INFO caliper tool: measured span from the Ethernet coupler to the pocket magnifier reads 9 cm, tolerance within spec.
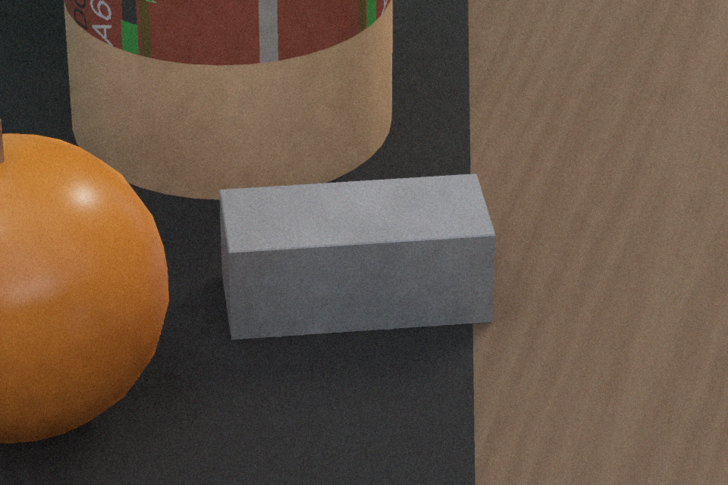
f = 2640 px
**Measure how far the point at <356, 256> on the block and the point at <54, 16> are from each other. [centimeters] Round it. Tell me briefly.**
Close to 19 cm.

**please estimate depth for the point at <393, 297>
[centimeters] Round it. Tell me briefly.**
64 cm from the camera.

